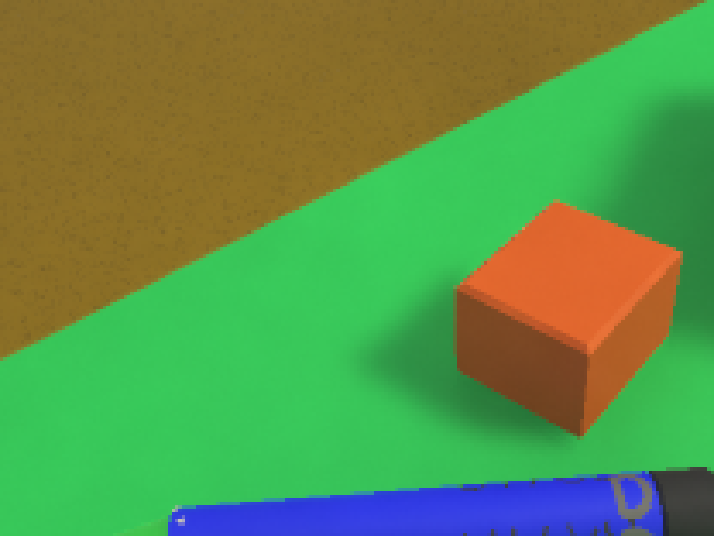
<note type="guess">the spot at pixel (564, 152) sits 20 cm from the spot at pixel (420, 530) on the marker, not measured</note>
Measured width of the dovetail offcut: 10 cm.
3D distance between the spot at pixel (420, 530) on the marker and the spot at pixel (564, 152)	15 cm
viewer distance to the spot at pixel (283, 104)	157 cm
